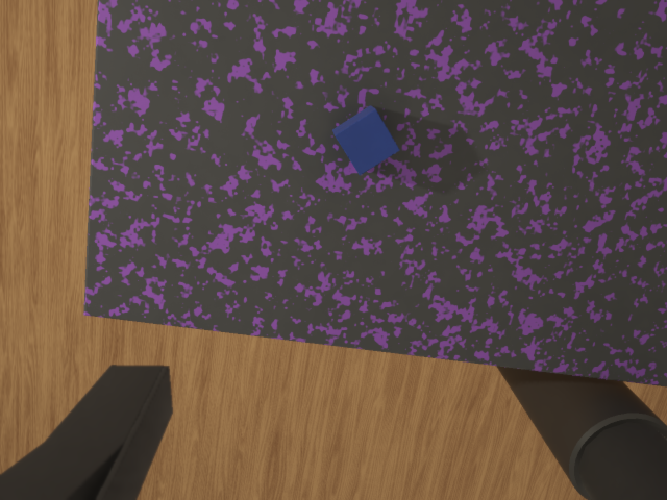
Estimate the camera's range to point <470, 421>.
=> 54.1 in
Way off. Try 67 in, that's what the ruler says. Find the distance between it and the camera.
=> 67 in
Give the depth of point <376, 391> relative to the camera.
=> 65.1 in
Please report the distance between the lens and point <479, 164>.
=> 20.8 in
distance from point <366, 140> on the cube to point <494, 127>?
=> 4.8 in
